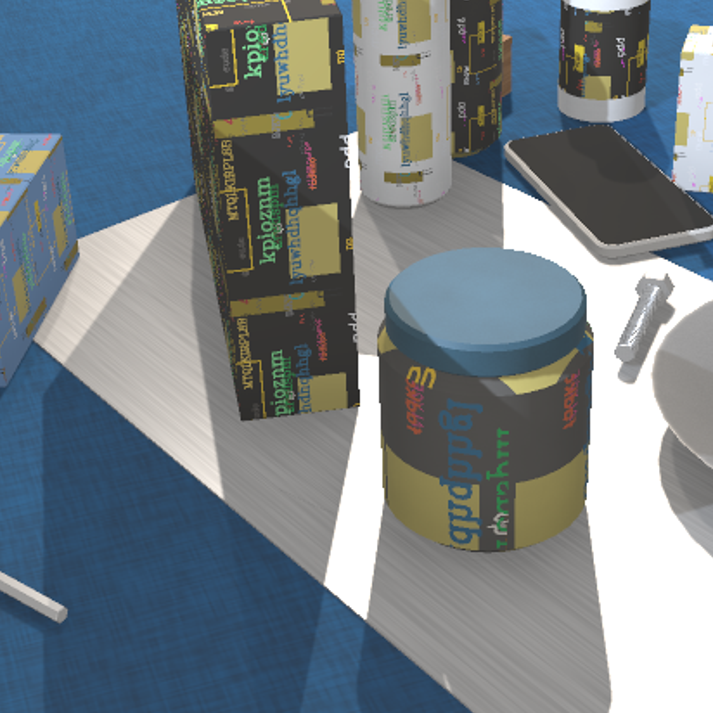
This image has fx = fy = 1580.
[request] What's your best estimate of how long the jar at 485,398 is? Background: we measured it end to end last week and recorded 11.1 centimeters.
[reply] 11.1 centimeters.
